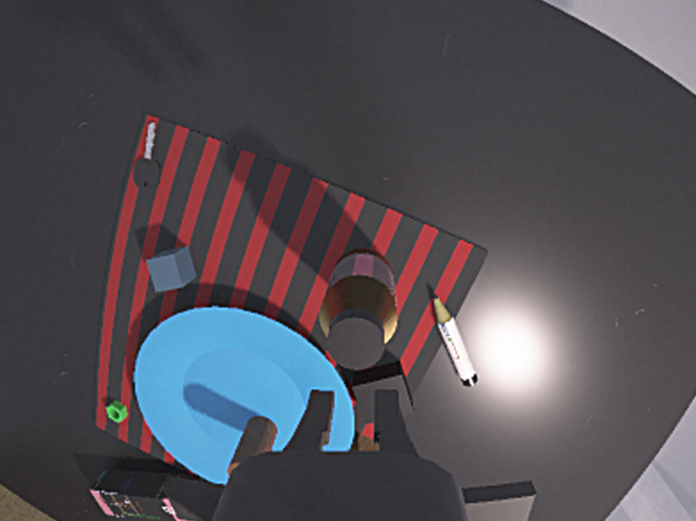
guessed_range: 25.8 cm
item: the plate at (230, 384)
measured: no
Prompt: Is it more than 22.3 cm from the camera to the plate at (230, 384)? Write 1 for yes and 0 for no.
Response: 1

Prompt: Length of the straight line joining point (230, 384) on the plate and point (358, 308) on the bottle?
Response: About 19 cm.

